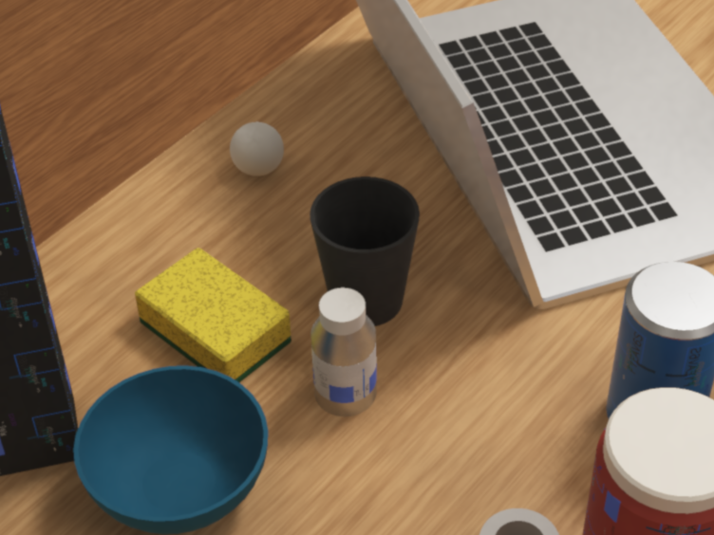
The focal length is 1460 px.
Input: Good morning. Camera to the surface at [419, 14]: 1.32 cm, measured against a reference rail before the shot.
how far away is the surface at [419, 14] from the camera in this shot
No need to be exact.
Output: About 1.32 m, going by the photo. Is 1.32 cm a typo?
